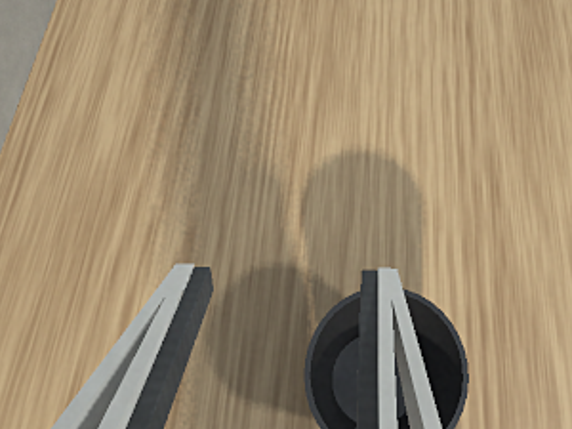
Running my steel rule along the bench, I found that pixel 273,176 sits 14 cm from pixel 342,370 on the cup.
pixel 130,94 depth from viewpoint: 44 cm
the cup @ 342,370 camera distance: 37 cm
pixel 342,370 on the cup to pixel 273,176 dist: 14 cm
